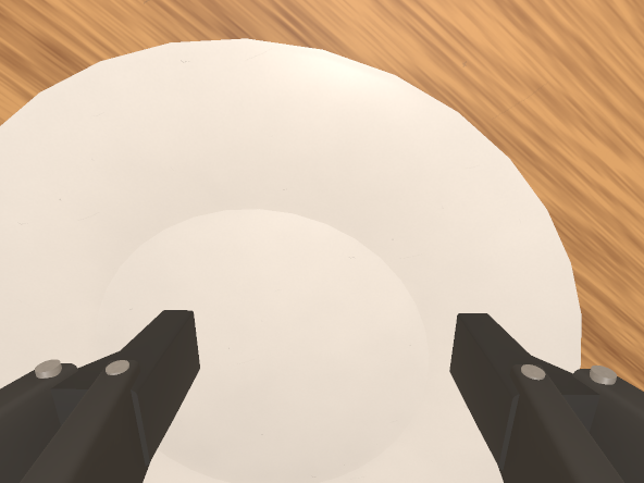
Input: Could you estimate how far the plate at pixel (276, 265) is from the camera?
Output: 14.7cm
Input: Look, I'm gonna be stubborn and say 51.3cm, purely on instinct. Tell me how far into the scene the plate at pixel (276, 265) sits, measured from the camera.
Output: 14.7cm
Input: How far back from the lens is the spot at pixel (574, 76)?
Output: 12.5cm
